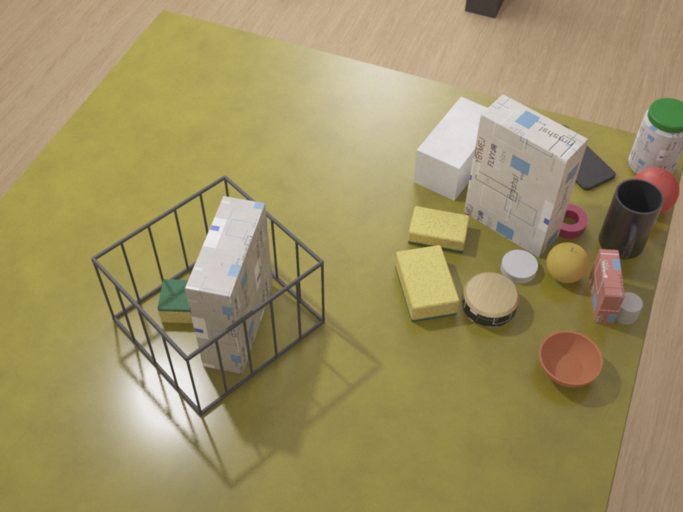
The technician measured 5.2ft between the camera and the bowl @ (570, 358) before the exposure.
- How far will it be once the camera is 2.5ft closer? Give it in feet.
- Going by the figure you gave, it's 2.7ft.
